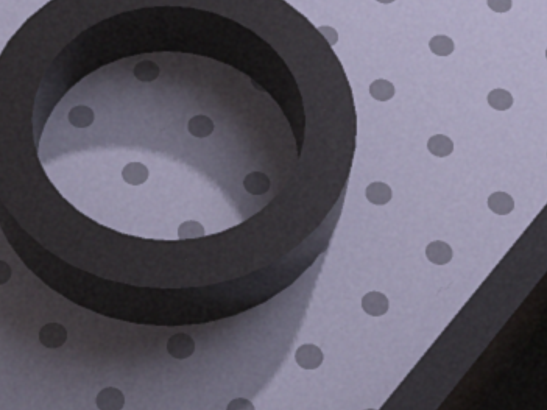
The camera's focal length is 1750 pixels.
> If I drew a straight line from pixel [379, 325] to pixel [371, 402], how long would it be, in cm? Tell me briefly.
In the real scene, pixel [379, 325] and pixel [371, 402] are separated by 2 cm, point to point.
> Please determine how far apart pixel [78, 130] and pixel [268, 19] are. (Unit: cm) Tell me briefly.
Straight-line distance, pixel [78, 130] to pixel [268, 19]: 6 cm.
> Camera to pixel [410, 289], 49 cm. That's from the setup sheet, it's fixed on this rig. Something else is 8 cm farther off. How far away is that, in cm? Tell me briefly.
Going by the figure you gave, it's 57 cm.
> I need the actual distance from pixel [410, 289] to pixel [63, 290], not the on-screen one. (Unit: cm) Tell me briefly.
The straight-line distance between pixel [410, 289] and pixel [63, 290] is 10 cm.
